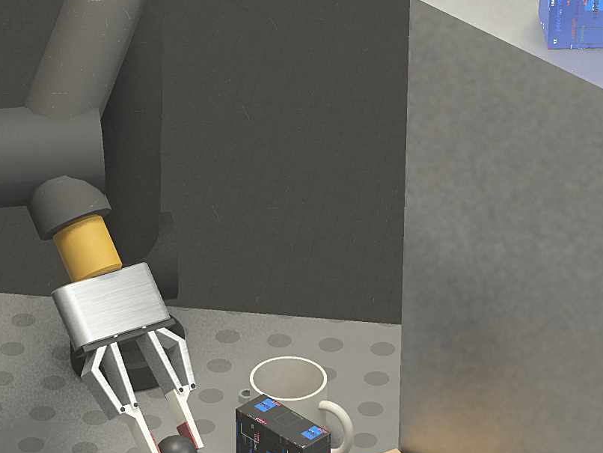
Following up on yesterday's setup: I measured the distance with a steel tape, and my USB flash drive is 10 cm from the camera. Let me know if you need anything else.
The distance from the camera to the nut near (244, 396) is 315 cm.
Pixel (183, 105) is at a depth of 520 cm.
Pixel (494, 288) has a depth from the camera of 279 cm.
